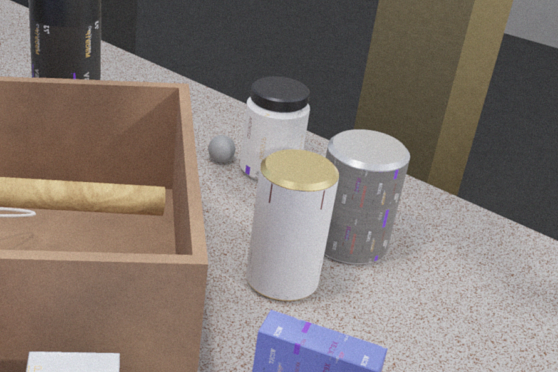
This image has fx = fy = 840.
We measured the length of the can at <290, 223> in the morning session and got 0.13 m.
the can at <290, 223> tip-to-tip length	0.13 m
